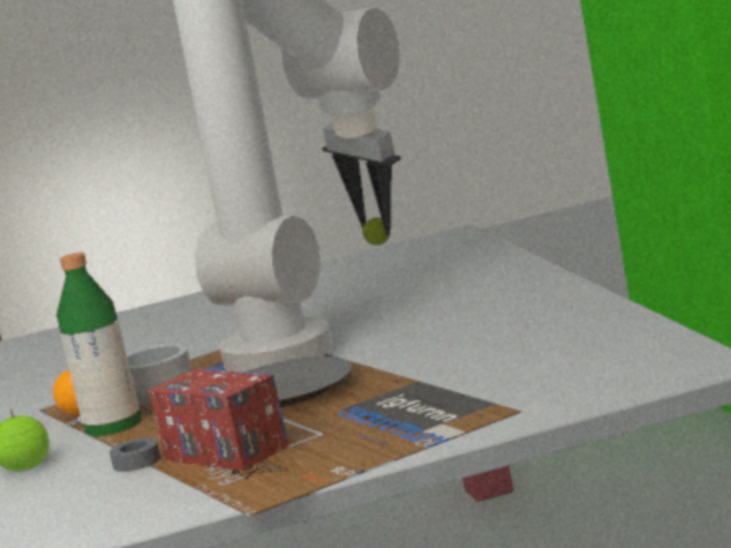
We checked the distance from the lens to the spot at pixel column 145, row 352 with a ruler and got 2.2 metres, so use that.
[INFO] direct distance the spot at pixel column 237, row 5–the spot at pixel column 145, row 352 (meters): 0.44
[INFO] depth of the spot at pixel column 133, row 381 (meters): 2.13
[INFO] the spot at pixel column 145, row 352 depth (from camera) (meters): 2.2
